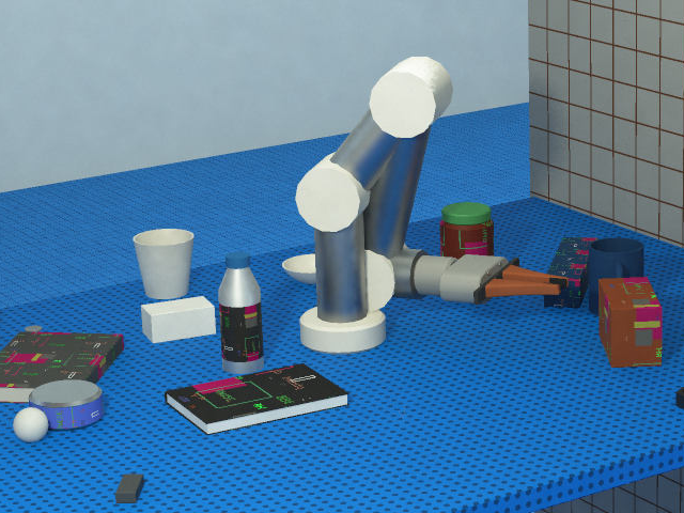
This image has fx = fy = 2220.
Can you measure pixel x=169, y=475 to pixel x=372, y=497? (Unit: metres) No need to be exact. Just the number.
0.2

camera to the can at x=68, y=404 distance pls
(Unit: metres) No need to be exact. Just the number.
2.6

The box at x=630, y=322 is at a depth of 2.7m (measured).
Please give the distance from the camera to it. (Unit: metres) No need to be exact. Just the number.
2.7

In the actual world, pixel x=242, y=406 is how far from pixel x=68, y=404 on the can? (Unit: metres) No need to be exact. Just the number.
0.2

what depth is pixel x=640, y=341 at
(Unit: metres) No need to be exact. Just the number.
2.7

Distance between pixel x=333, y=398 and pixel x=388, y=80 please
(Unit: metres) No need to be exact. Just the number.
0.4

